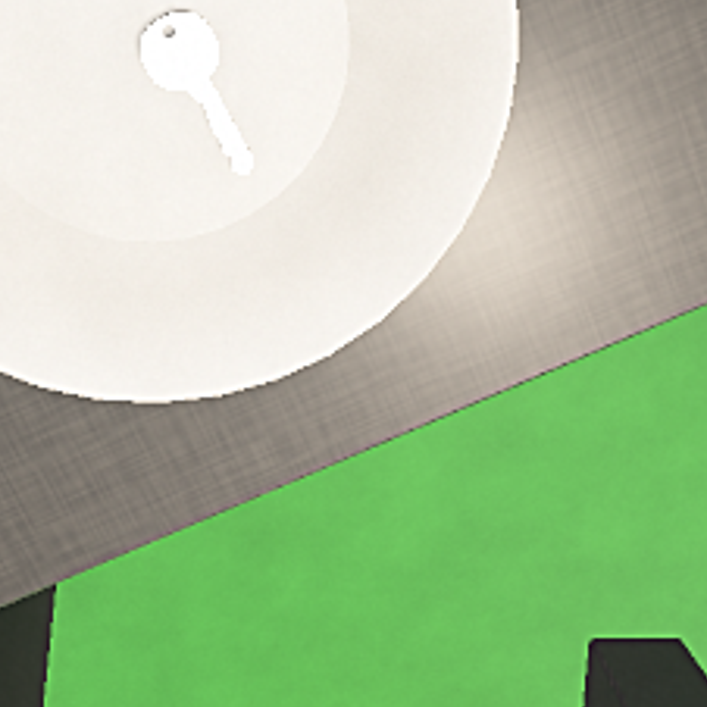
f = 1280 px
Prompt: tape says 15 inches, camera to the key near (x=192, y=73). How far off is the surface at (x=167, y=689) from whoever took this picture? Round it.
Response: Approx. 50 inches.

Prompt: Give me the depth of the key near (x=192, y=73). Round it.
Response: 15 inches.

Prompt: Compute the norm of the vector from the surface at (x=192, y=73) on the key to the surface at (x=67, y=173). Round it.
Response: Approx. 2 inches.

